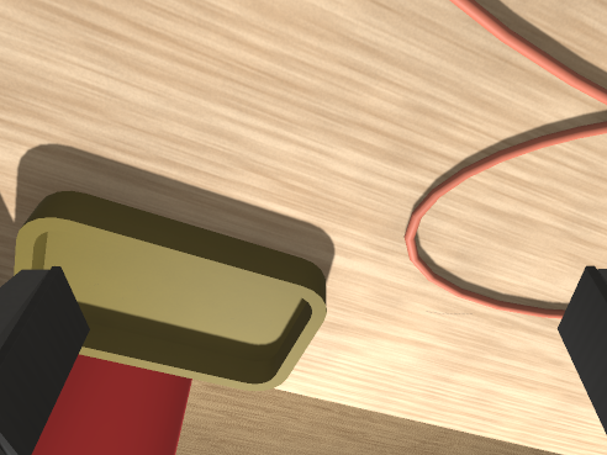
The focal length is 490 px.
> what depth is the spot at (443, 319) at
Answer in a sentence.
The depth is 20.5 cm.
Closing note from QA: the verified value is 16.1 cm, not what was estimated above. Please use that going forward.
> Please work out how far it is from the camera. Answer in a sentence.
It's 16.1 cm, as stated.
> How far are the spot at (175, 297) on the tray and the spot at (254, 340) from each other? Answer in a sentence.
I get 3.1 cm.
